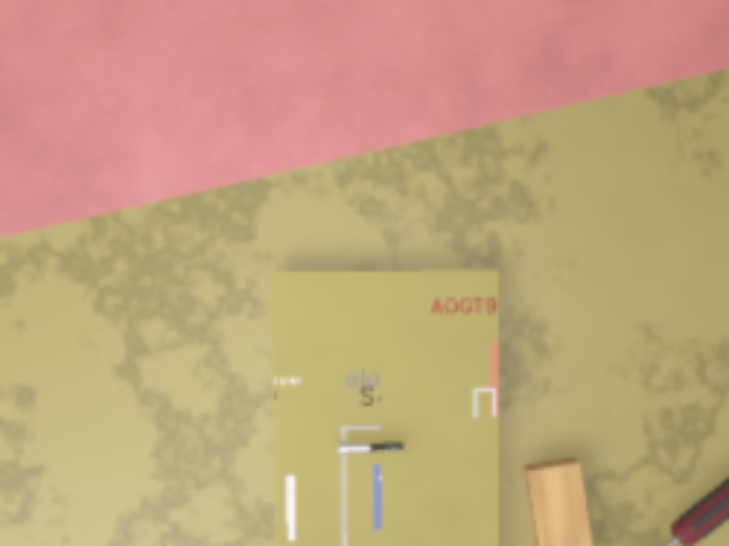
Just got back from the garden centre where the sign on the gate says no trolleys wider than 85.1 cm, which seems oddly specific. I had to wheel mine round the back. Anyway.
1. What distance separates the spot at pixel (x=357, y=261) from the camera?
I'd say 39.6 cm.
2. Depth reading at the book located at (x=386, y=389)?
Its depth is about 37.6 cm.
